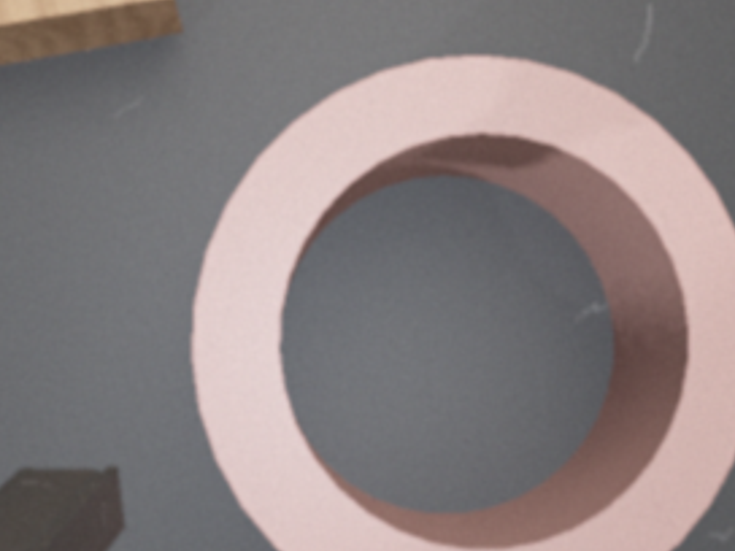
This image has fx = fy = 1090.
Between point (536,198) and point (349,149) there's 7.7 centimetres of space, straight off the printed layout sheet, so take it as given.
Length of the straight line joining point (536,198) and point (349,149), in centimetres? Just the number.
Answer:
7.7
